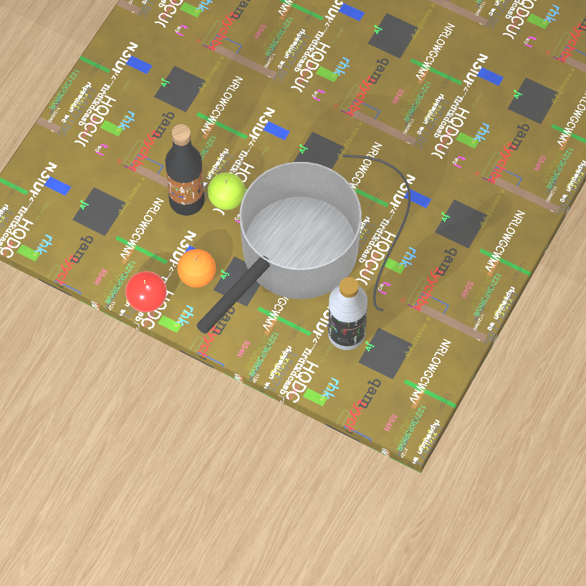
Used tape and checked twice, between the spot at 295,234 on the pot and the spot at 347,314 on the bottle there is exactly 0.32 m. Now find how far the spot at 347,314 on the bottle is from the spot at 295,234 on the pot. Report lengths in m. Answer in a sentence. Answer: The 3D distance between the spot at 295,234 on the pot and the spot at 347,314 on the bottle comes to 0.32 m.
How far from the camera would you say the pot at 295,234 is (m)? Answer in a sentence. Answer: The distance between the lens and the pot at 295,234 is 5.01 m.
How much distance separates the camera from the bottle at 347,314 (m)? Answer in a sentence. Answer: The camera is separated from the bottle at 347,314 by 4.75 m.
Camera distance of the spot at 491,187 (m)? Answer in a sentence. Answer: The spot at 491,187 is at a depth of 5.06 m.
